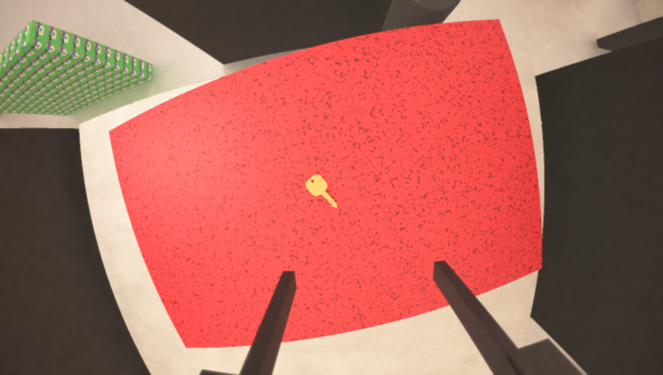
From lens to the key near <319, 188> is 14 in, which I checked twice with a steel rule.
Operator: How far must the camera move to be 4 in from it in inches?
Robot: 10
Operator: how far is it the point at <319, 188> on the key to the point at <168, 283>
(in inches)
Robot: 11.9
